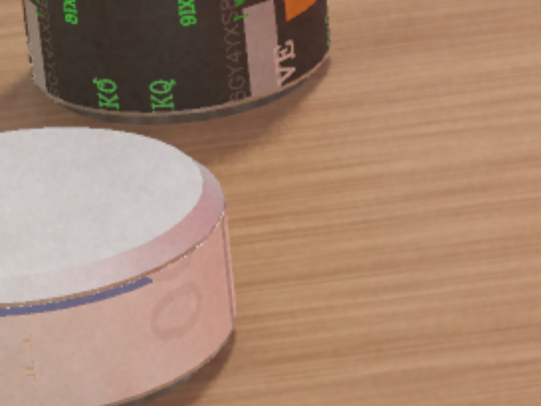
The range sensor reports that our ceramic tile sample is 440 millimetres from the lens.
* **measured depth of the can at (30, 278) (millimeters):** 850
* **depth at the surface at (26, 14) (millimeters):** 1019
